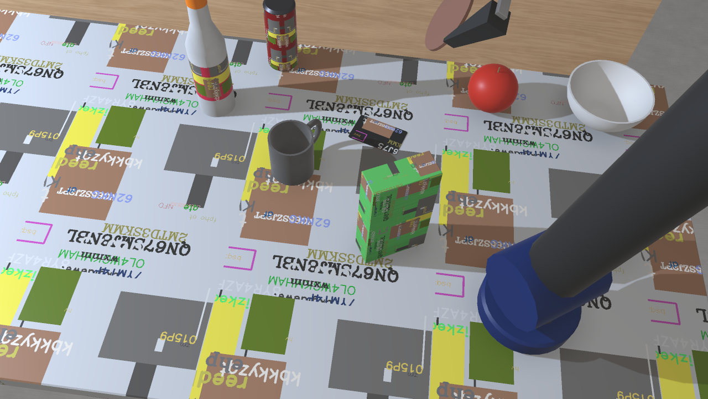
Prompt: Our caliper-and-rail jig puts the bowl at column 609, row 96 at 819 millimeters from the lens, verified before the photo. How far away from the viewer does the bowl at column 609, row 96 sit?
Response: 819 millimeters

